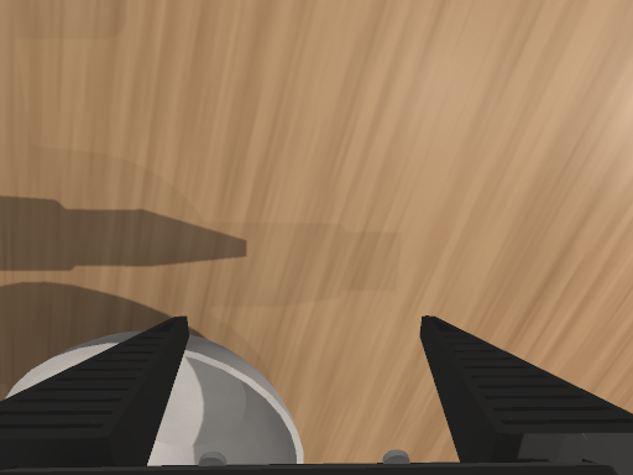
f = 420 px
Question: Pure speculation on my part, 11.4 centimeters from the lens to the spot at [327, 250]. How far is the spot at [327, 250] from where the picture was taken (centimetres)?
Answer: 18.5

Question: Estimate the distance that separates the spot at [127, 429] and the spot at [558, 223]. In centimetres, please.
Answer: 17.9

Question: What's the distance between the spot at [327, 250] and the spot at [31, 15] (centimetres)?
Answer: 13.9

